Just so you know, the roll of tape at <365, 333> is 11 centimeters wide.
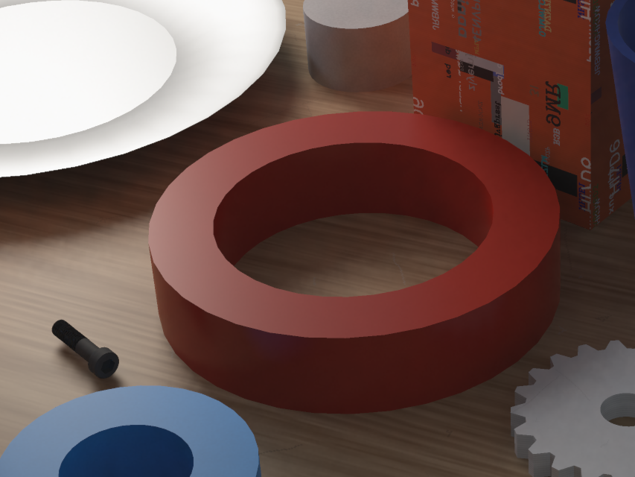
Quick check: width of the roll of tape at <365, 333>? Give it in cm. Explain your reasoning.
Actual size ≈ 11.0 cm (your figure)
Answer: 11.0 cm
